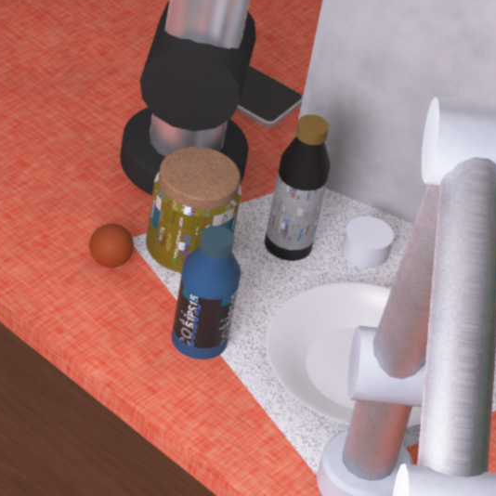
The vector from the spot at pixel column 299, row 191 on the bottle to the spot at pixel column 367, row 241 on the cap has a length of 0.1 metres.
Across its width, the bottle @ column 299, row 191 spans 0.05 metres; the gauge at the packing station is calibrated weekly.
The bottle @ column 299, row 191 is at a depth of 2.07 metres.
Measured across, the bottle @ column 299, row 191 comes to 0.05 metres.
